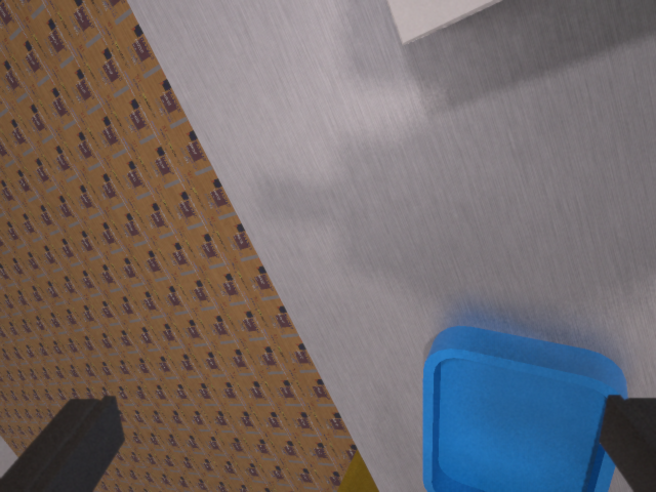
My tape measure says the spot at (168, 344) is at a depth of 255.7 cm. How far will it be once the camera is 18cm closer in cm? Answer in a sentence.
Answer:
Going by the figure you gave, it's 237.7cm.
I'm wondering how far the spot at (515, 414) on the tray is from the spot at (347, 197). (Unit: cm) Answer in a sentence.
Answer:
The direct distance between the spot at (515, 414) on the tray and the spot at (347, 197) works out to 20.2cm.
